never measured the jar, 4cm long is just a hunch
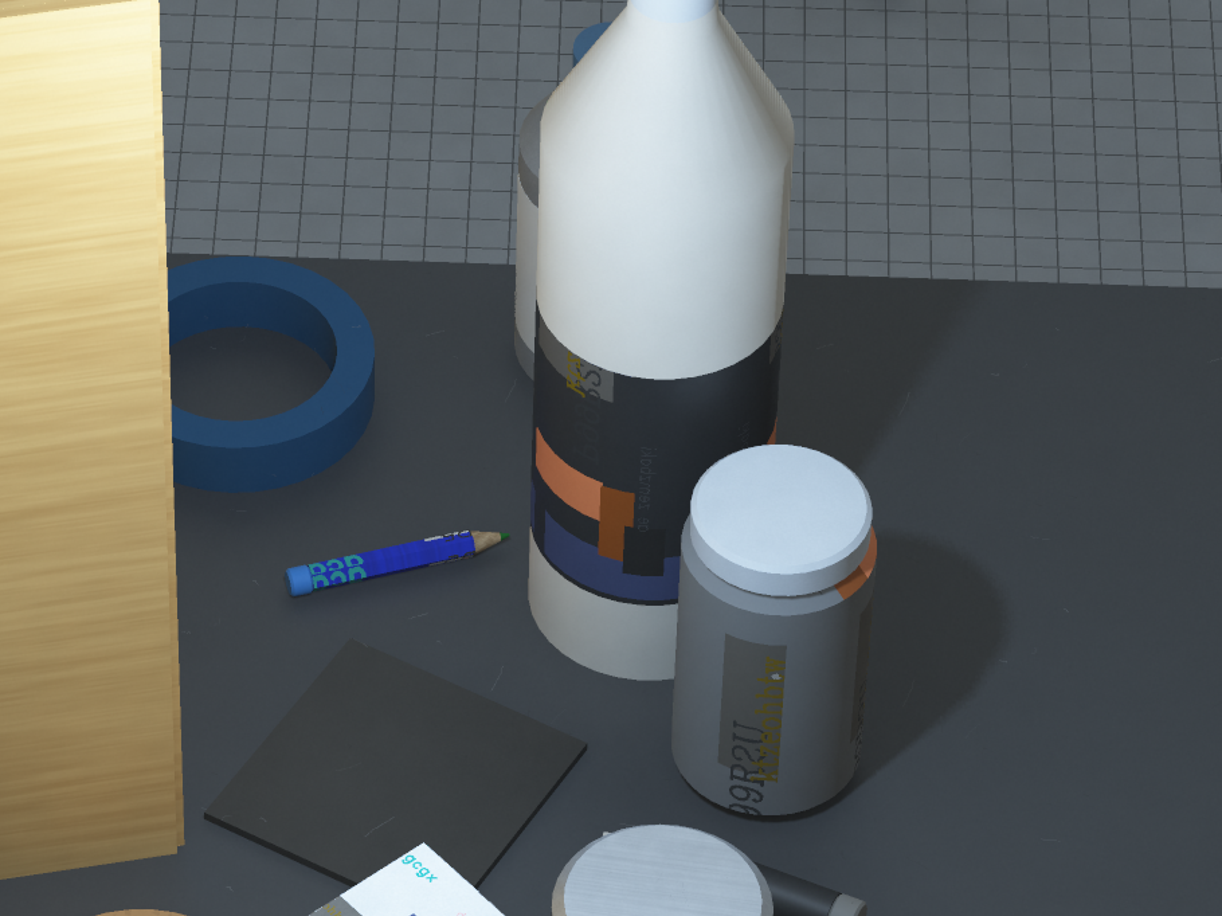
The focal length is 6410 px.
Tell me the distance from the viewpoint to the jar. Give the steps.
Actual size ≈ 13.9 cm
Edges: (765, 815), (784, 444)
Apparent size = √((784 - 765)² + (815 - 444)²) = 371 px
Distance from the camera = focal length · actual size / apparent size = 6410 · 13.9 / 371 = 240.2 cm
